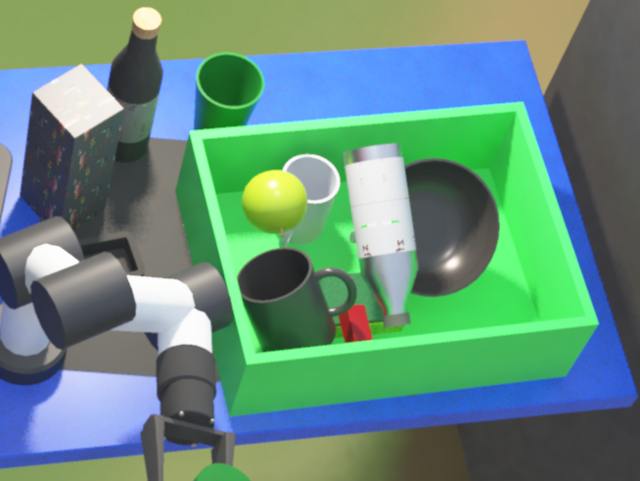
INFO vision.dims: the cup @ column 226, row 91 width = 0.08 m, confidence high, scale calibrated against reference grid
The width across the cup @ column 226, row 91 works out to 0.08 m.
